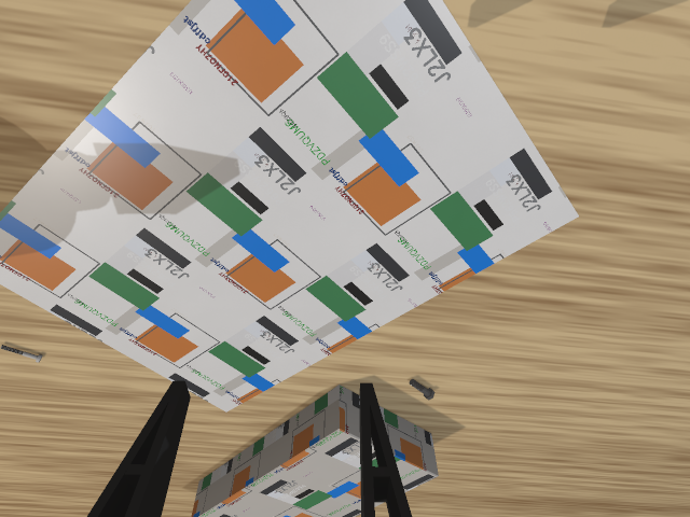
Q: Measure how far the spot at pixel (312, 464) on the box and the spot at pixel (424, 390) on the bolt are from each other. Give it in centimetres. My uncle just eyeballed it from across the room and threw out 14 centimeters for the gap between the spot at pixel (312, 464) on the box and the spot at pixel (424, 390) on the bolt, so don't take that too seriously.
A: About 10.3 centimeters apart.
